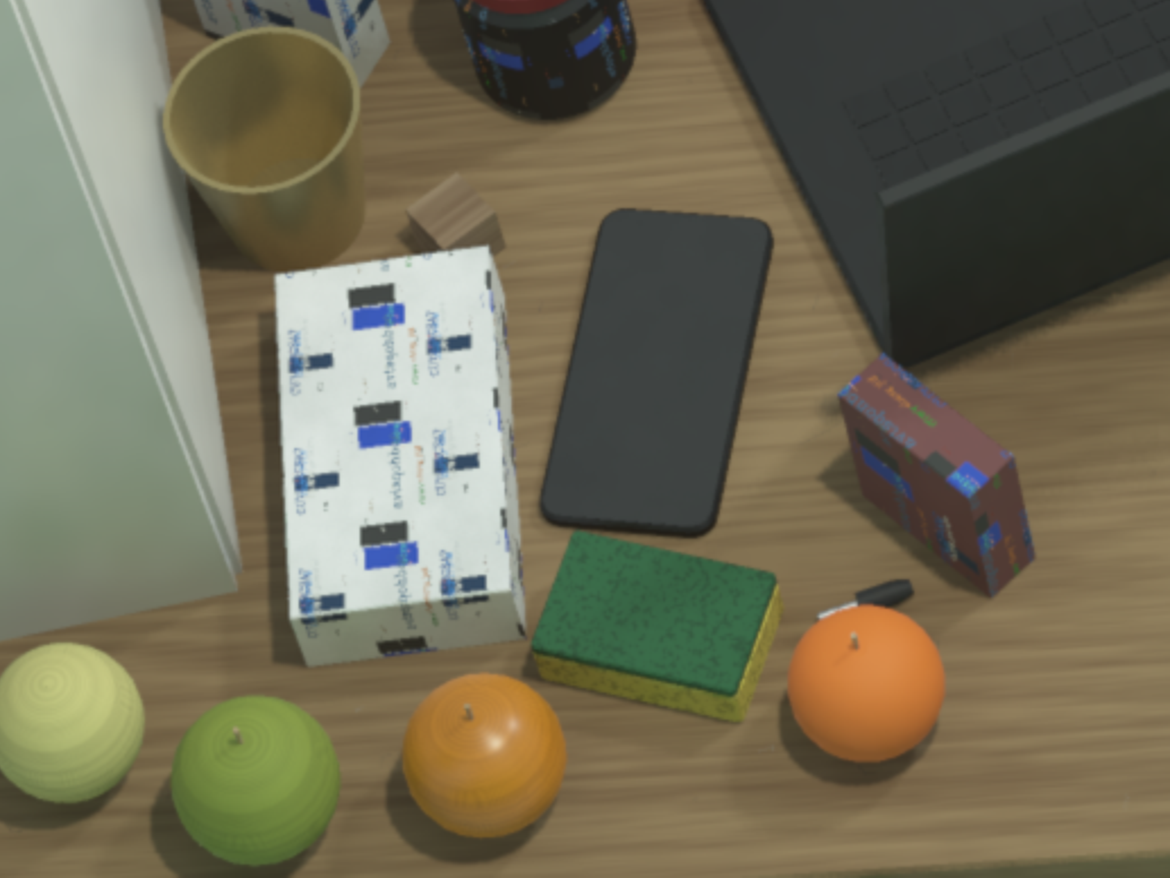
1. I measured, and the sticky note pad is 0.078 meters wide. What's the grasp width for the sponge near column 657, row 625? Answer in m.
About 0.06 meters
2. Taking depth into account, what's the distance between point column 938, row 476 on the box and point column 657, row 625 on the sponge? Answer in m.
About 0.14 meters
